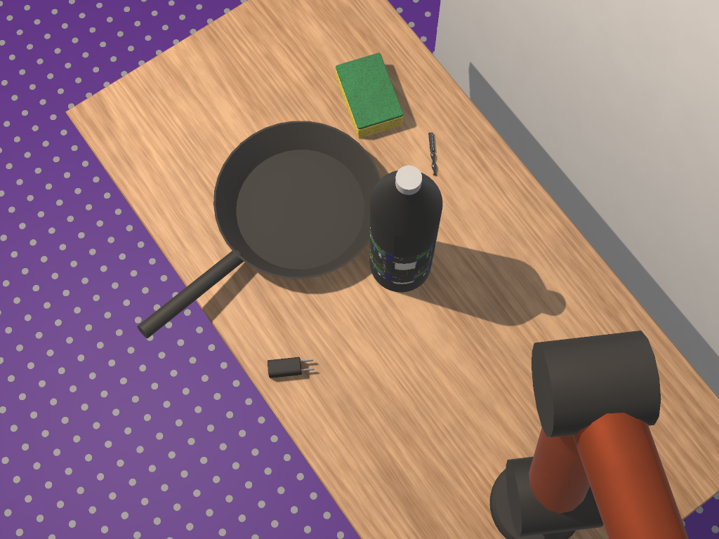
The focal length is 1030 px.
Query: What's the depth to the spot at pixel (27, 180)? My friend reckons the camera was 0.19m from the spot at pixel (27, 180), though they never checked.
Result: 2.45m
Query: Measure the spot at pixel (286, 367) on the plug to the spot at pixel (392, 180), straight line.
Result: 0.33m
